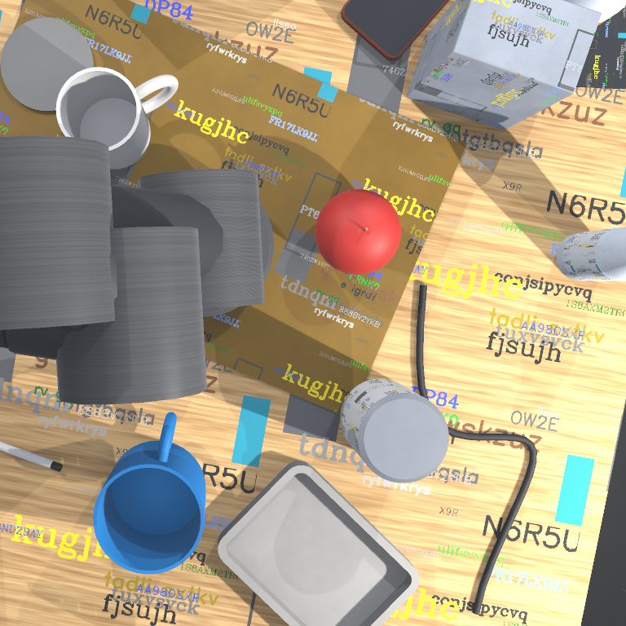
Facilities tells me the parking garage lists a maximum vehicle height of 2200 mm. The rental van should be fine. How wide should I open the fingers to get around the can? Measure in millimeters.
70 mm

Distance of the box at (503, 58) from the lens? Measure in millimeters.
630 mm

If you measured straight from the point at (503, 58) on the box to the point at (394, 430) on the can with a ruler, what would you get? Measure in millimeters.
298 mm

